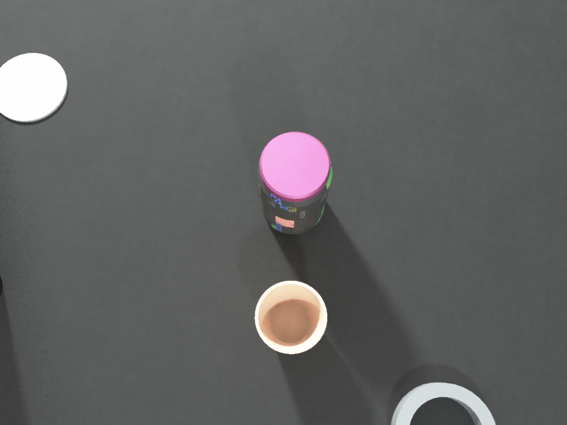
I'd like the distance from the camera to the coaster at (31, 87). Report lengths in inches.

about 27.2 inches

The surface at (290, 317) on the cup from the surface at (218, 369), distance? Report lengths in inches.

about 3.7 inches

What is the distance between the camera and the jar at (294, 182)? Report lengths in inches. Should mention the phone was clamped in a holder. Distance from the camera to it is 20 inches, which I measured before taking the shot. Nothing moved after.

20 inches

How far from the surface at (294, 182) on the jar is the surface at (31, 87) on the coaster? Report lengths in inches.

about 14.6 inches

